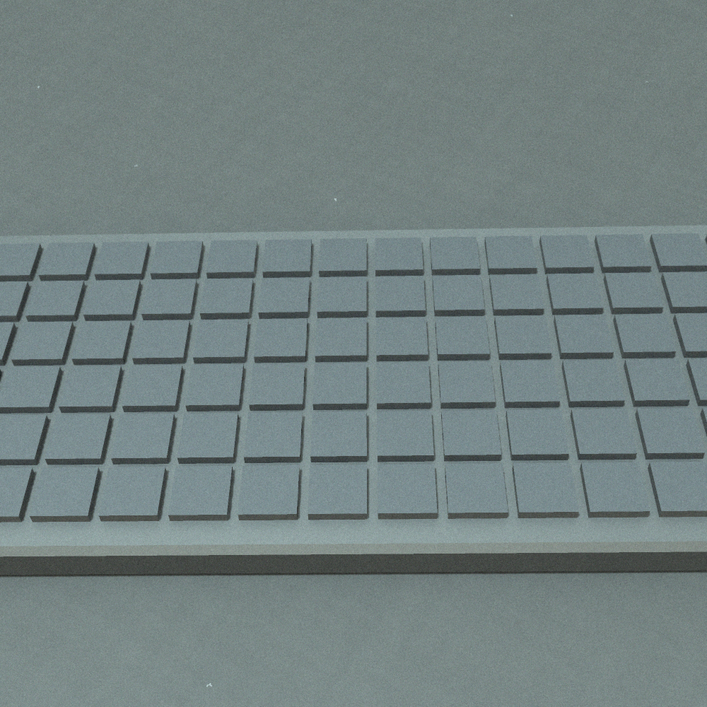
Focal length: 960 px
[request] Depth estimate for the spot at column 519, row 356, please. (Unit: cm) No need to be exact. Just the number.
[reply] 30
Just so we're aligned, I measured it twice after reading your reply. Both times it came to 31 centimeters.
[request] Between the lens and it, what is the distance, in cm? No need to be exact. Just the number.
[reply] 31
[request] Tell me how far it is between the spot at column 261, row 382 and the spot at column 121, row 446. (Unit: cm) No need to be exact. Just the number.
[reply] 5
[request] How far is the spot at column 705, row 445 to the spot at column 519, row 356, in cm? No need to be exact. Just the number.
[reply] 6
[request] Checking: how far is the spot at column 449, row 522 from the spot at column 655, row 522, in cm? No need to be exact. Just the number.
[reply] 6
